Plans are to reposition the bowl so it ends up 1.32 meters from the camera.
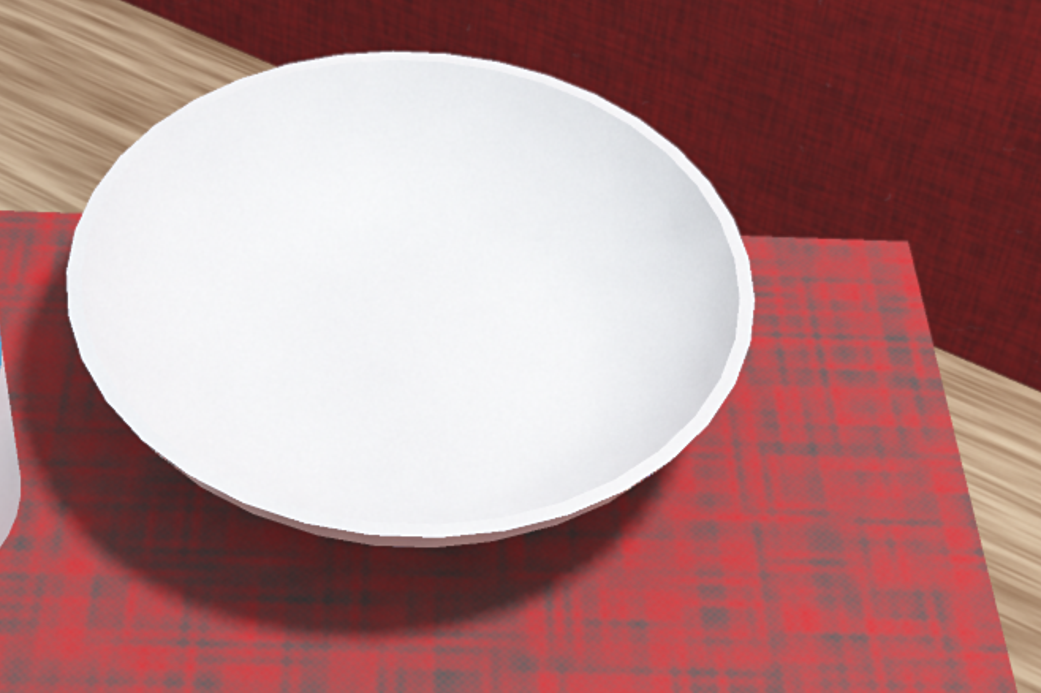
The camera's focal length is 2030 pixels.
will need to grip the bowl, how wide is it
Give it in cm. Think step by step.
Distance: about 41.8 cm
Opposite edges: (68, 299), (753, 299)
Apparent span = 753 - 68 = 685 px
Real span = distance * apparent span / focal length = 41.8 * 685 / 2030 = 14.1 cm
